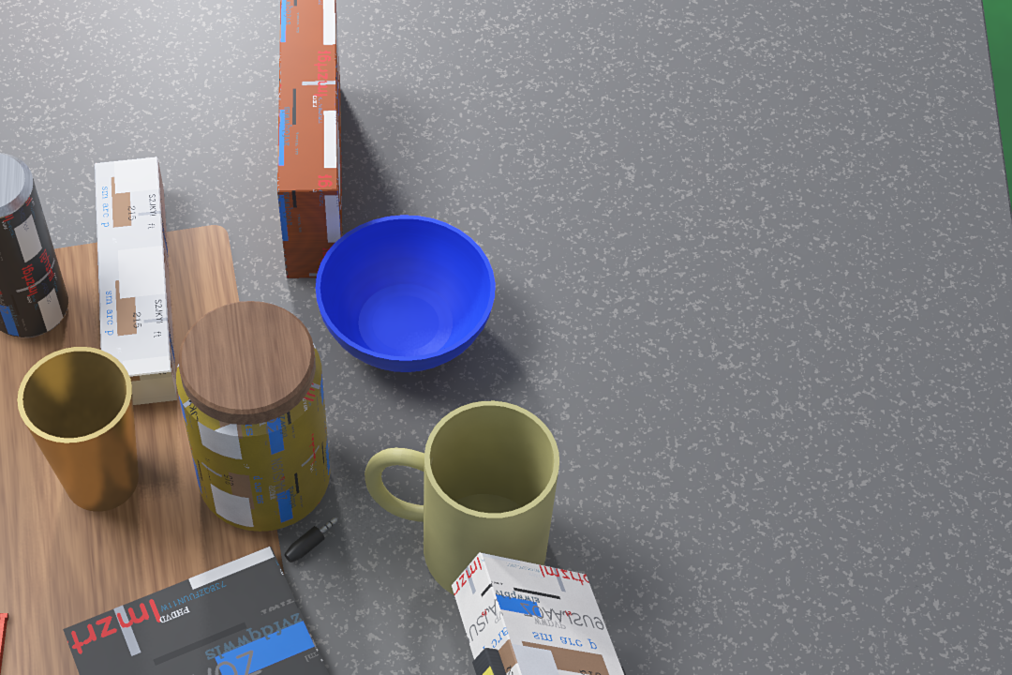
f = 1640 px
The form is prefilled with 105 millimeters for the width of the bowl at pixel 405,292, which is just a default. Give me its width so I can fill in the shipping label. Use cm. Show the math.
Depth ~ 107.5 cm
Opposite edges: (316, 293), (494, 293)
Span in the image = 494 - 316 = 178 px
Actual span = depth * span in the image / focal length = 107.5 * 178 / 1640 = 11.7 cm
